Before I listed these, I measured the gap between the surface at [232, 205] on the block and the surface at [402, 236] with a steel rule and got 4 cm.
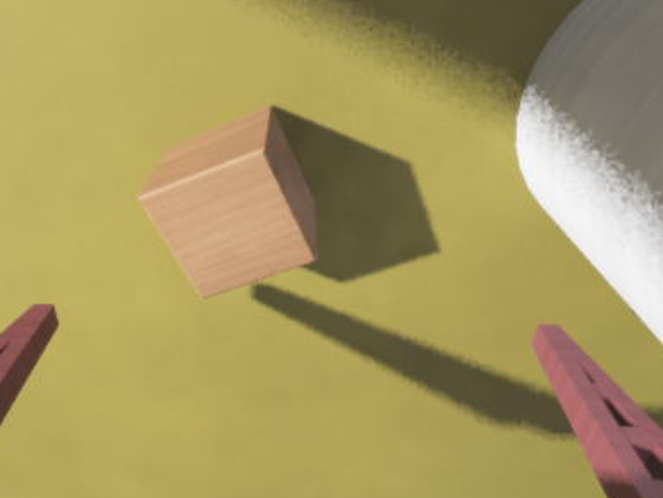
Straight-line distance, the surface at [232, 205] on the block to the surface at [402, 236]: 4 cm.
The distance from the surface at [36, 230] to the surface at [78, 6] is 4.4 cm.
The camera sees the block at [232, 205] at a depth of 7.2 cm.
